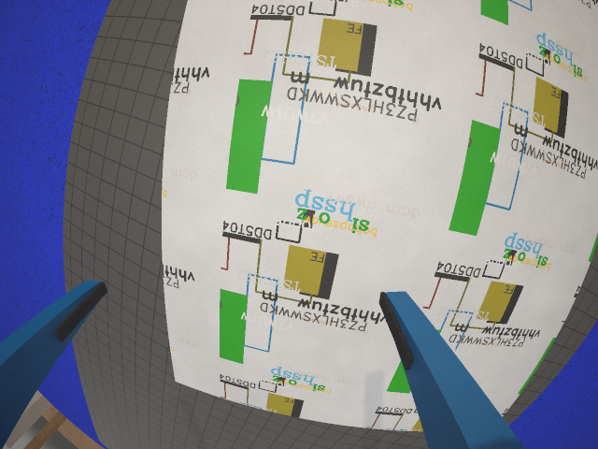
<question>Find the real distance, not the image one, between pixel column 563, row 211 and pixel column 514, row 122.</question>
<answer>4.8 cm</answer>
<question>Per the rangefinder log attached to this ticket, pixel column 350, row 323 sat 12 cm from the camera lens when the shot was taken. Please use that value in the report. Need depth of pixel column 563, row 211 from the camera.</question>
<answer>9.1 cm</answer>
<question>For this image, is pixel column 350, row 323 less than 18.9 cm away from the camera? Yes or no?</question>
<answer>Yes</answer>
